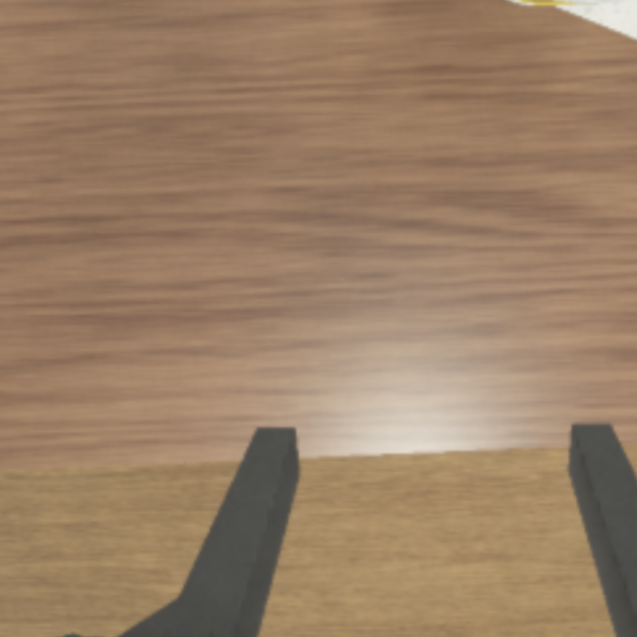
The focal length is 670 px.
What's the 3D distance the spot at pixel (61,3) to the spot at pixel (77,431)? 7.2 inches or so.
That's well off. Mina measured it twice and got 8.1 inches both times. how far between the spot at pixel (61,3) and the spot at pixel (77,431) It comes to 8.1 inches.
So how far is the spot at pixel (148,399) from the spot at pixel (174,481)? It comes to 47.8 inches.
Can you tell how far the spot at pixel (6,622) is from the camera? 69.4 inches.
